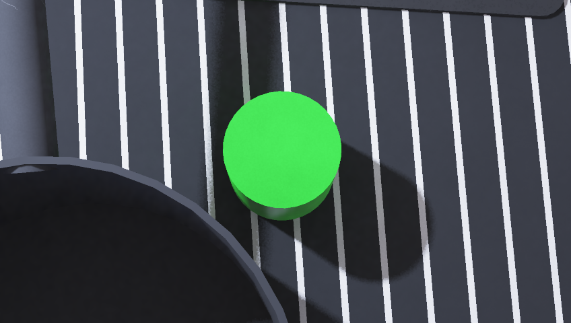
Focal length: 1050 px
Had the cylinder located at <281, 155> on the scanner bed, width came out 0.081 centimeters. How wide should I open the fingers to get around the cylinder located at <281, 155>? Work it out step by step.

0.081 centimeters can't be right, so I'll go by the picture.
Distance ≈ 46.0 cm
Endpoints: (228, 173), (339, 136)
Apparent size = √((339 − 228)² + (173 − 136)²) = 117 px
Real size = distance × apparent size / focal length = 46.0 × 117 / 1050 = 5.1 cm
